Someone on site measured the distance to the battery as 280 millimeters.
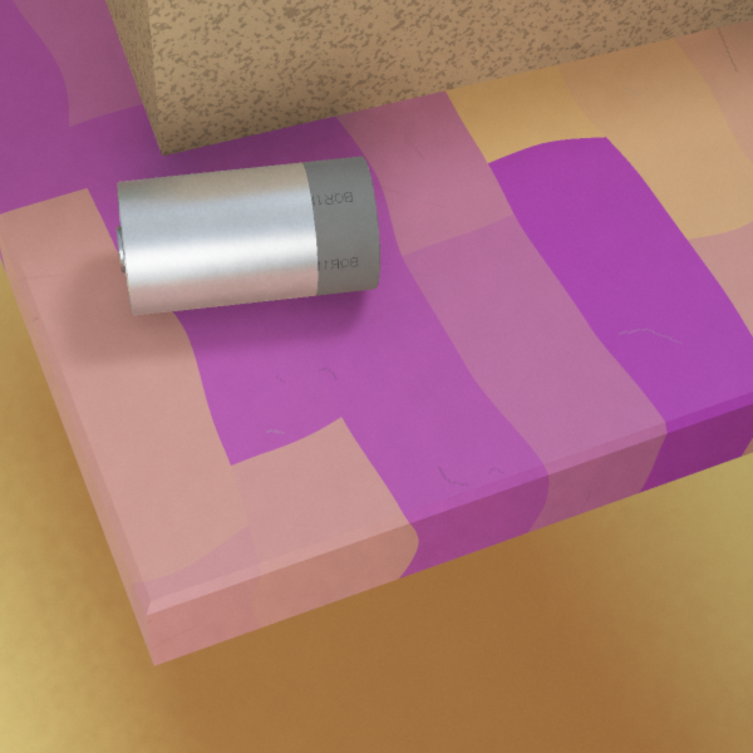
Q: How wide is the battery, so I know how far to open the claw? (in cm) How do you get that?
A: Distance from the camera ~ 28.0 cm, as given
Edge pixels: (241, 169), (255, 302)
Size in pixels = sqrt((255 - 241)**2 + (302 - 169)**2) = 134 px
Focal length ~ 1570 px
Physical size = distance from the camera * size in pixels / focal length = 28.0 * 134 / 1570 = 2.4 cm
